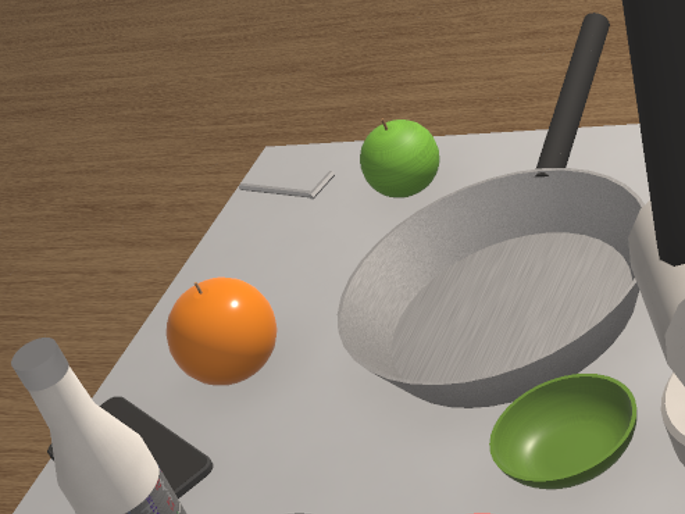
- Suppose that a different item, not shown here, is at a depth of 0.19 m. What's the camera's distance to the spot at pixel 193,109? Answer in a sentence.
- It's 3.46 m away.
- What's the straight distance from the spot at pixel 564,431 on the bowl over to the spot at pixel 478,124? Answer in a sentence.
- That's roughly 1.73 m.
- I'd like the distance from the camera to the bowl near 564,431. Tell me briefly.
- 1.39 m or so.
